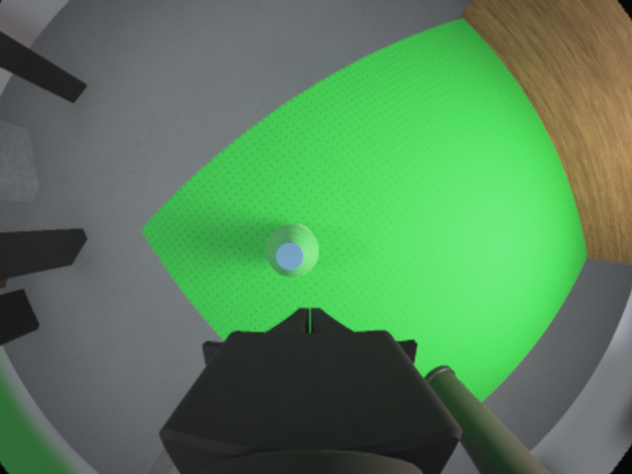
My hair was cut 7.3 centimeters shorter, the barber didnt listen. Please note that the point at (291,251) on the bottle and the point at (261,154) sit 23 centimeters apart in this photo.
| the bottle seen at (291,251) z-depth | 25.6 centimeters |
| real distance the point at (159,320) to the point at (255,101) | 121.1 centimeters |
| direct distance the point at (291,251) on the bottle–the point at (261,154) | 23 centimeters |
